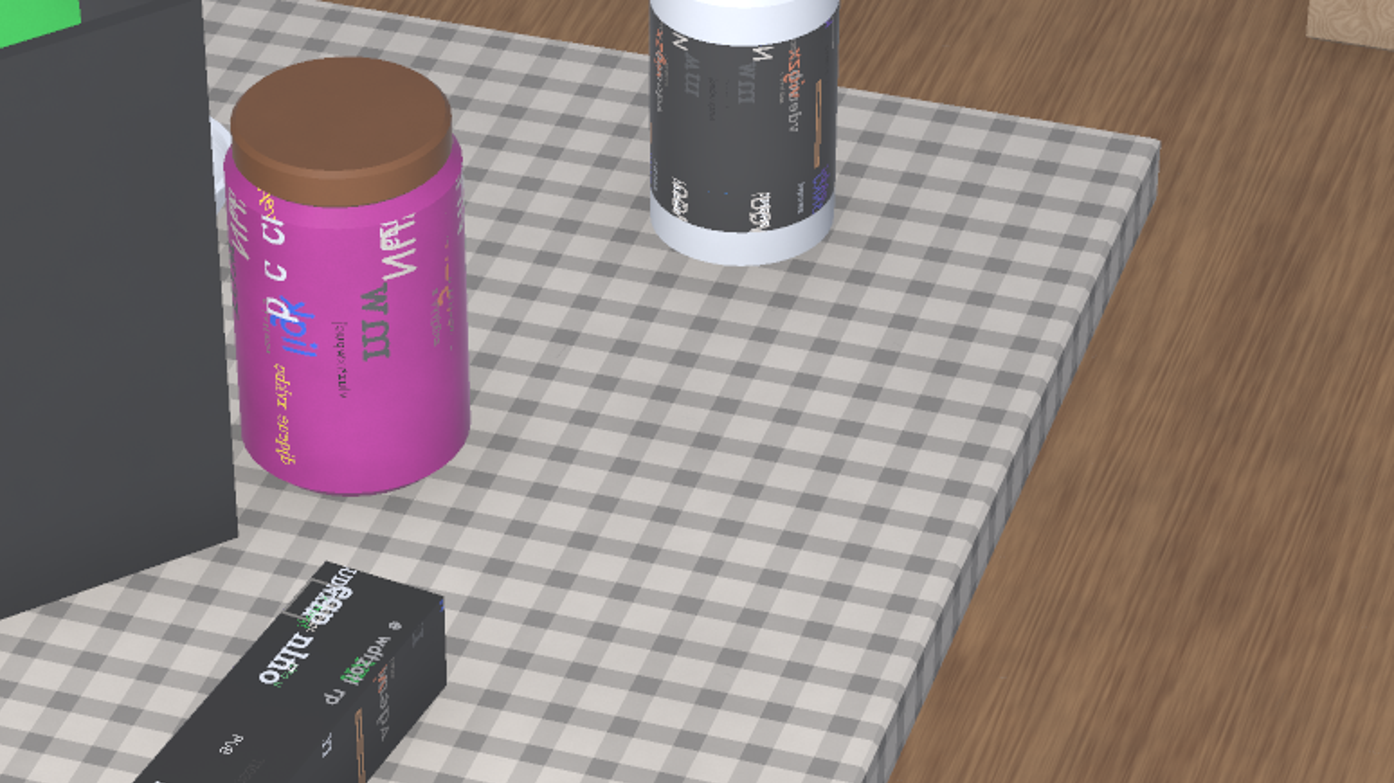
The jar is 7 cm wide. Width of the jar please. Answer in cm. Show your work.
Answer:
Real size = 7.0 cm (given)
No estimate is needed, so the answer is 7.0 cm.
